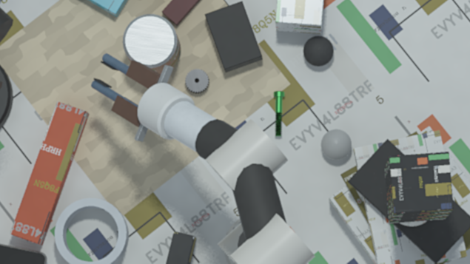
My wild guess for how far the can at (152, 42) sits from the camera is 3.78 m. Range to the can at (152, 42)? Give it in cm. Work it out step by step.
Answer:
Physical size: about 8.0 cm
Endpoints: (125, 30), (180, 53)
Size in the image = sqrt((180 - 125)^2 + (53 - 30)^2) = 60 px
Focal length: about 2530 px
Depth = focal length * physical size / size in the image = 2530 * 8.0 / 60 = 337.3 cm
